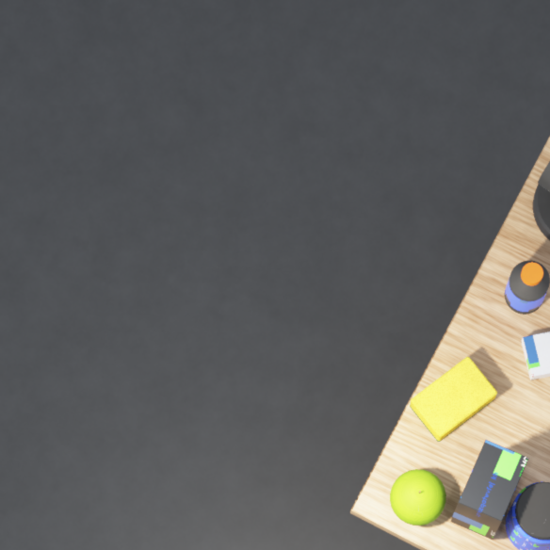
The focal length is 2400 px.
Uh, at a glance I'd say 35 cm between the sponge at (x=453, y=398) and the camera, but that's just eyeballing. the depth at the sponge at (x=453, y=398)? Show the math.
True size ≈ 10.8 cm
Opposite edges: (422, 422), (483, 375)
Size in pixels = √((483 − 422)² + (422 − 375)²) = 77 px
Depth = focal length × true size ÷ size in pixels = 2400 × 10.8 ÷ 77 = 336.6 cm
